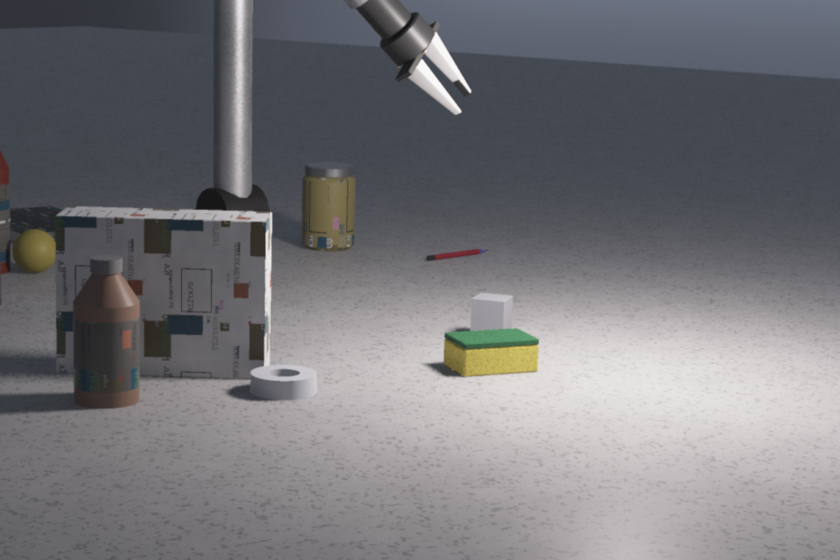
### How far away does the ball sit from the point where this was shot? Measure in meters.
2.25 m.

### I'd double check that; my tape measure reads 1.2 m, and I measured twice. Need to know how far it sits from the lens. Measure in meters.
1.2 m.

